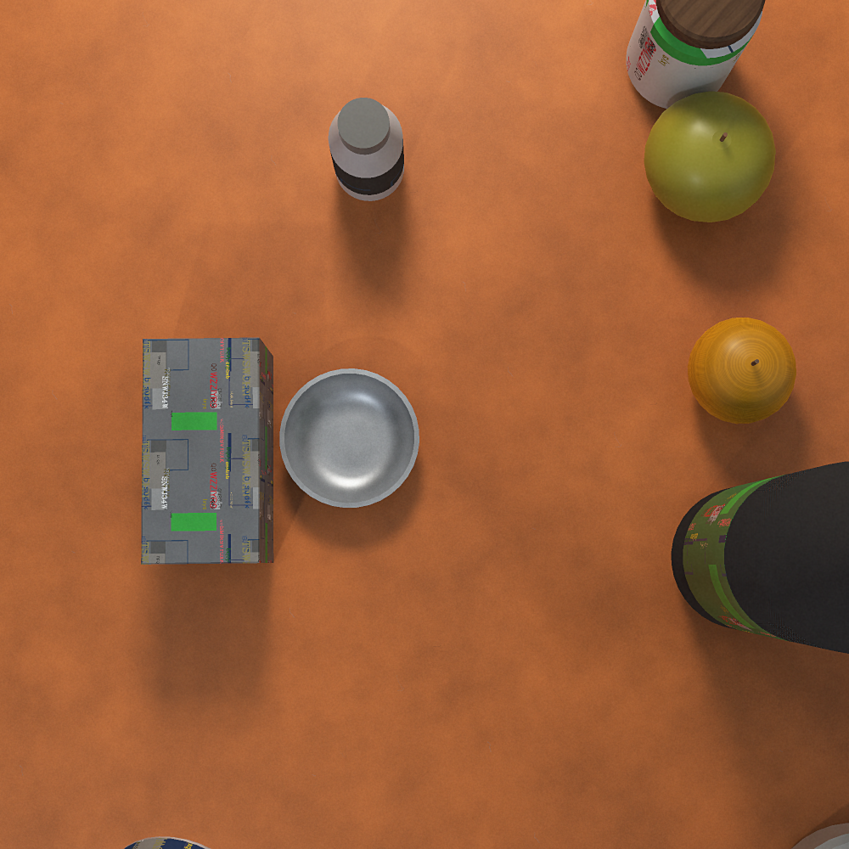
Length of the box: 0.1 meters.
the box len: 0.1 meters
